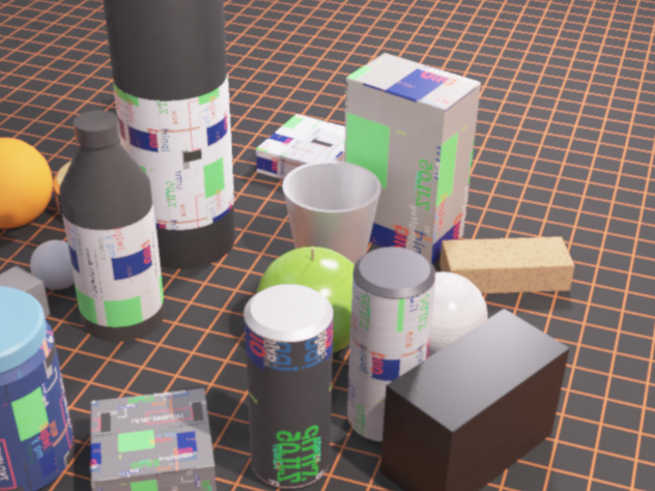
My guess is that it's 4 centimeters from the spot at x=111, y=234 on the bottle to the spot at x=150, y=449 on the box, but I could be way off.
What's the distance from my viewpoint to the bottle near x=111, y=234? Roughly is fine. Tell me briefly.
74 centimeters, roughly.
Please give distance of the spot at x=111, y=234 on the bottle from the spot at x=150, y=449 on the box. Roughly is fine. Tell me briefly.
That's roughly 16 centimeters.
